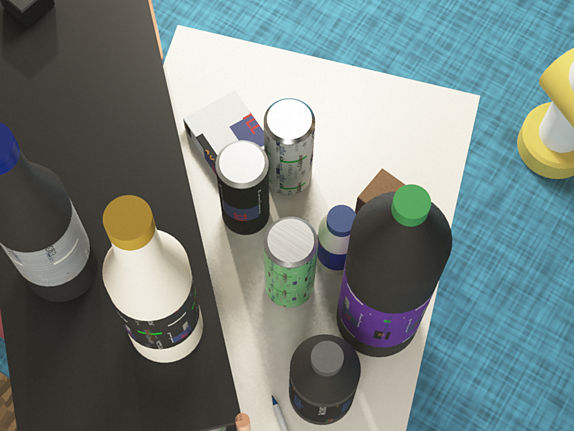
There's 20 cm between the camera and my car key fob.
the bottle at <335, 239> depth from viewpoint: 103.6 cm
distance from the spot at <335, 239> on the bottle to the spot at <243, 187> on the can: 10.8 cm
